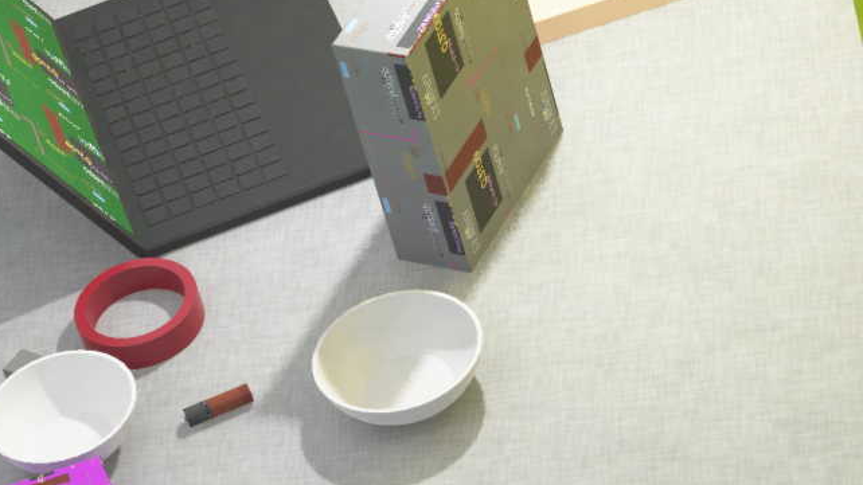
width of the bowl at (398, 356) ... 0.4 ft.
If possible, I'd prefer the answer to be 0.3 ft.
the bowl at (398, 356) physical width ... 0.4 ft.
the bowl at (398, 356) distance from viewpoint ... 10.6 ft.
